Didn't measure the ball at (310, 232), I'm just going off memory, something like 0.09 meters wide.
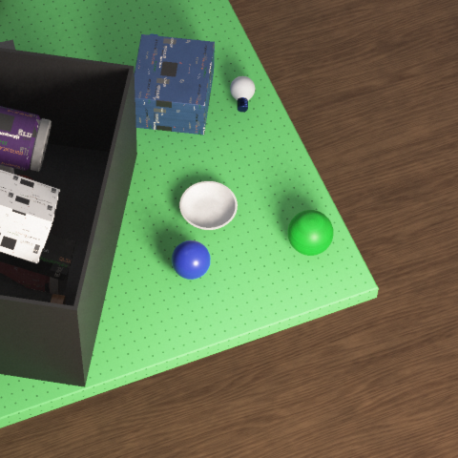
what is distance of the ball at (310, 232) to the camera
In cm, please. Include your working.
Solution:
True size ~ 6.5 cm
Endpoints: (294, 216), (326, 248)
Size in the image = sqrt((326 - 294)**2 + (248 - 216)**2) = 45 px
Focal length ~ 1700 px
Depth = focal length * true size / size in the image = 1700 * 6.5 / 45 = 245.6 cm
